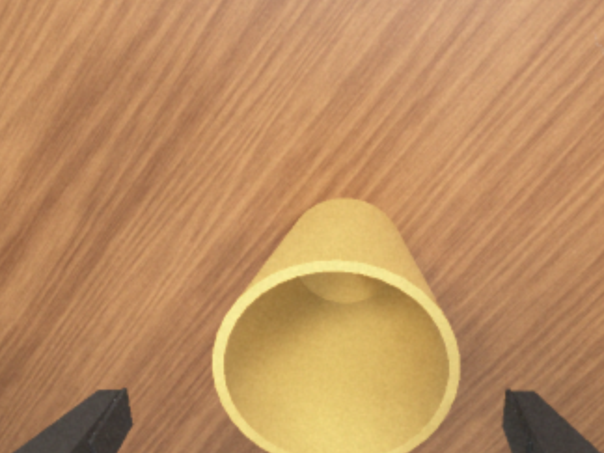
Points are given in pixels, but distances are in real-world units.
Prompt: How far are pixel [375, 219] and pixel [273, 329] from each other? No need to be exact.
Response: 5 centimeters

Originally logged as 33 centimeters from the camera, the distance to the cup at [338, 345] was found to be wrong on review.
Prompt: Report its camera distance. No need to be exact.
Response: 21 centimeters

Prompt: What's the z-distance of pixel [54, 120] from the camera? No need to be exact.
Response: 23 centimeters

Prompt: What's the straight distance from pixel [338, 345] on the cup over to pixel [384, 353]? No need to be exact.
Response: 2 centimeters

